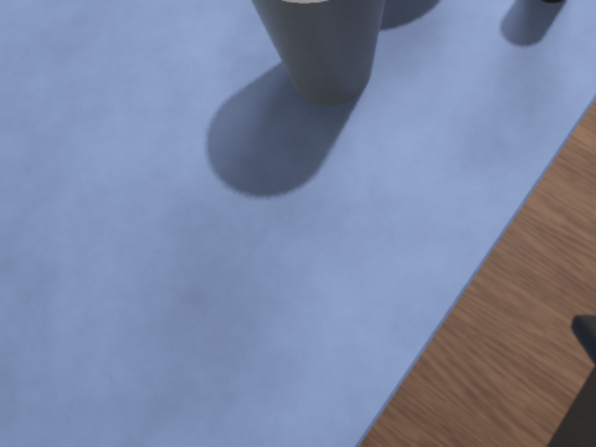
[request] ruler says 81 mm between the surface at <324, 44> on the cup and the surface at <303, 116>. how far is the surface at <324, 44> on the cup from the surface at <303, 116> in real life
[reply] 81 mm.
